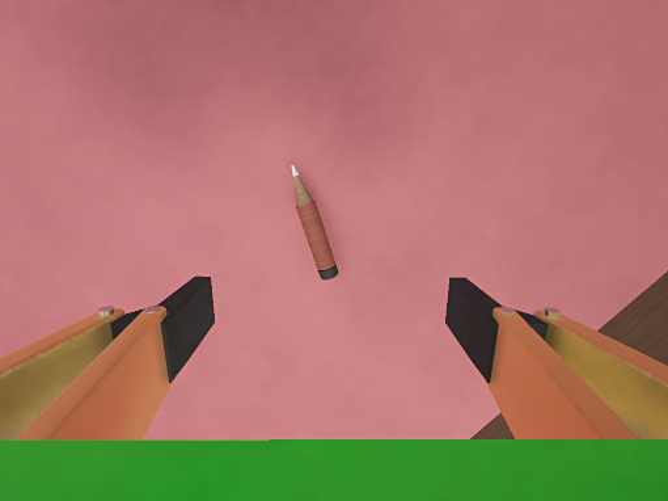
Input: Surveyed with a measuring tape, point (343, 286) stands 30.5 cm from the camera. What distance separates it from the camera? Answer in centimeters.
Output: 30.5
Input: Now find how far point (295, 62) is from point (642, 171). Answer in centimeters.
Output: 28.9
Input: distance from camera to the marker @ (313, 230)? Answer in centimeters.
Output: 27.2
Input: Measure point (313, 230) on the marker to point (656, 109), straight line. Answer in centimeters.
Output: 28
